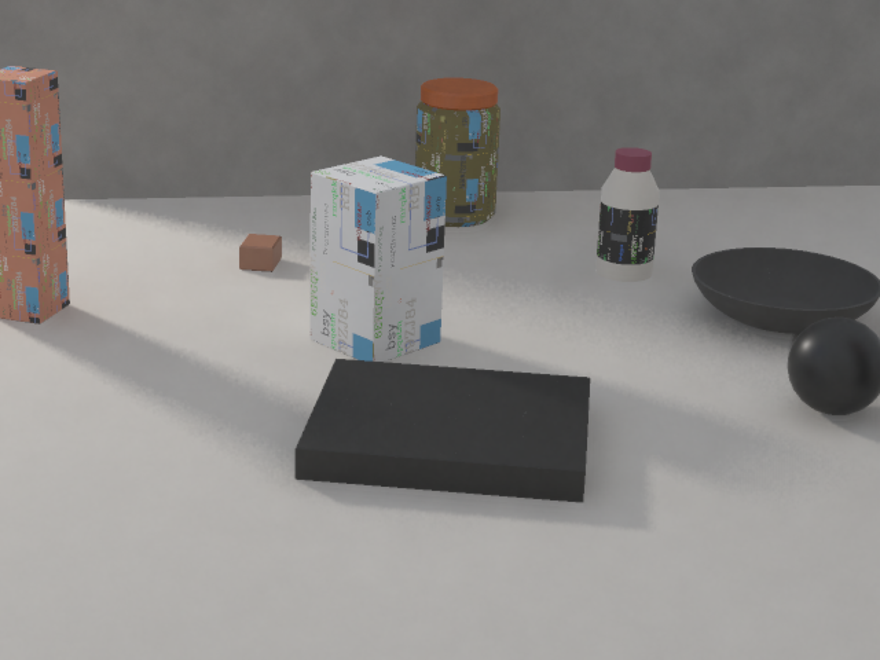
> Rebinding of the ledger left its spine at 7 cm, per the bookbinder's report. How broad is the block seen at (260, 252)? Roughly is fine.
3 cm
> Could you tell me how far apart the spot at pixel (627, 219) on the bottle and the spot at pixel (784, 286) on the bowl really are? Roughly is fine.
14 cm
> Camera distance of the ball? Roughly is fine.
104 cm
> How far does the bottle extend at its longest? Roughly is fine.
11 cm
